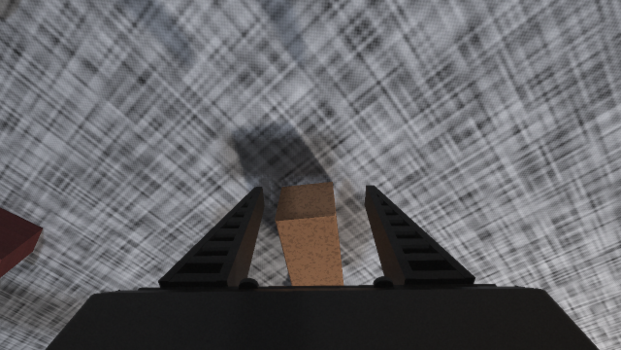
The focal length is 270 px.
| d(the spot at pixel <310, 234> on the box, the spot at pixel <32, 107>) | 0.18 metres |
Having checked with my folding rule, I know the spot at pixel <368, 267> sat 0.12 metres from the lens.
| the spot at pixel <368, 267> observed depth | 0.12 metres |
